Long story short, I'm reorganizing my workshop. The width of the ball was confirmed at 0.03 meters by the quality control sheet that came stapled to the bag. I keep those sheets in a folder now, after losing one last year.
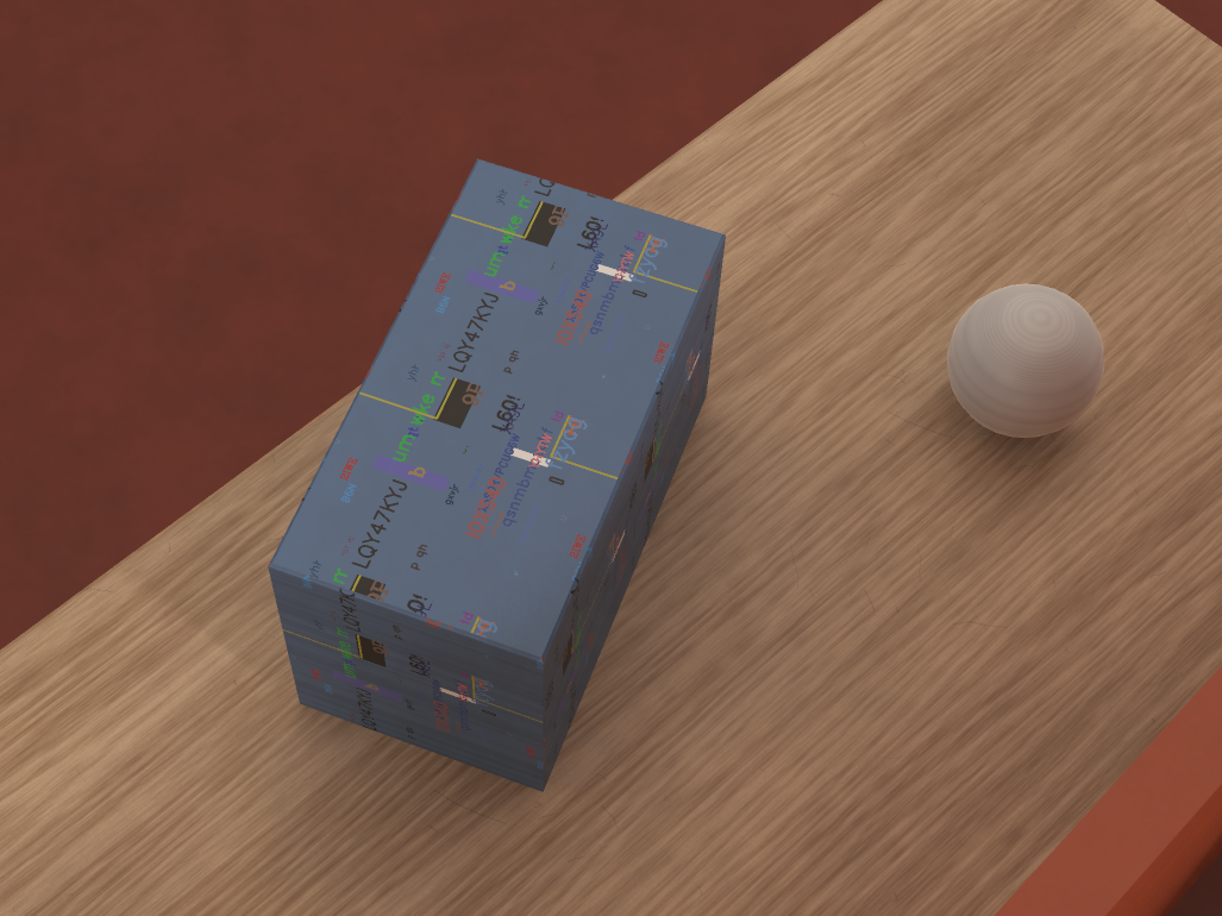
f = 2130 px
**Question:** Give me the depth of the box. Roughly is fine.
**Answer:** About 0.37 meters.

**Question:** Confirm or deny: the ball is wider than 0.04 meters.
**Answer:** No.

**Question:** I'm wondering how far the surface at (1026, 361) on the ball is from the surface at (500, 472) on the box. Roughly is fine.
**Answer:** About 0.11 meters.

